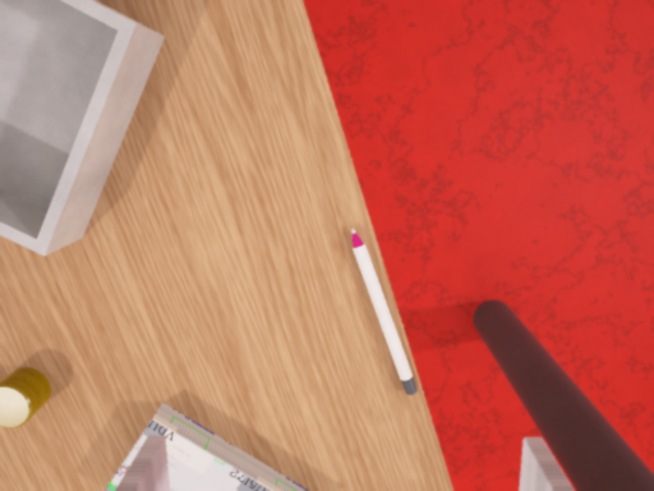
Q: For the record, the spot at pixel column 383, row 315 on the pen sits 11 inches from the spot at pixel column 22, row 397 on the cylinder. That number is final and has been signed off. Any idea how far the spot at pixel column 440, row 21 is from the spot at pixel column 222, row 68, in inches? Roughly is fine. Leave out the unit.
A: 38
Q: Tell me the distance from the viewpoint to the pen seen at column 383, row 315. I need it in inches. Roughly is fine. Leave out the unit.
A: 16
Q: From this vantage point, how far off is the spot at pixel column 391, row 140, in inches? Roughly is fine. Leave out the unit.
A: 51
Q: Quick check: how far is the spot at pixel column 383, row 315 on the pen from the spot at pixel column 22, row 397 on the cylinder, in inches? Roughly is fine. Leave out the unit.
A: 11
